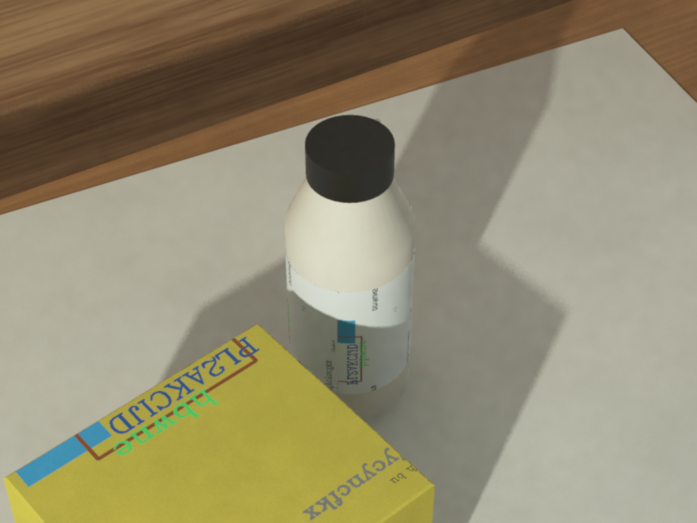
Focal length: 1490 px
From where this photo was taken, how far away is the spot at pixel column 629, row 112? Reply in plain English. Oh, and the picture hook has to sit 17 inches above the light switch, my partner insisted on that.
The range from the camera to the spot at pixel column 629, row 112 is 27.2 inches.
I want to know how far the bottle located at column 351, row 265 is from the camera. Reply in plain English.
In camera coordinates, the bottle located at column 351, row 265 has a depth of 19.9 inches.
